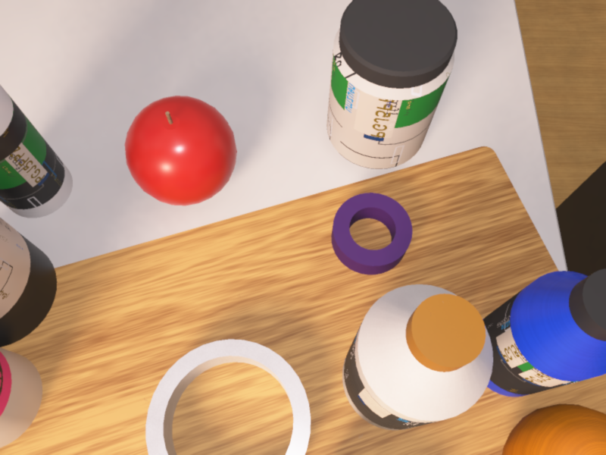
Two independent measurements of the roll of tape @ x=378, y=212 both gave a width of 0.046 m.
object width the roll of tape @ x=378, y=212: 0.046 m
